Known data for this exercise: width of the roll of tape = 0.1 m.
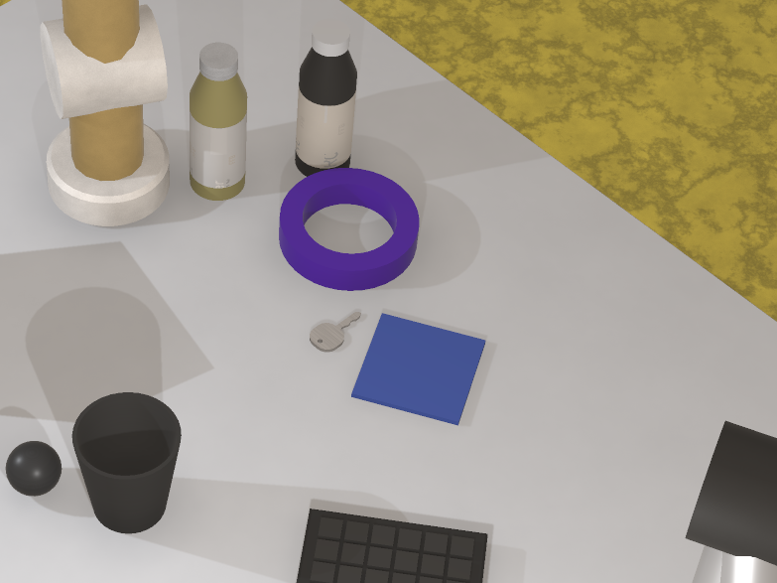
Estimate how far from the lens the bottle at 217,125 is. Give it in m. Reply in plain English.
That's 1.49 m.
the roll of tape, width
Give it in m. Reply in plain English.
It's 0.1 m.
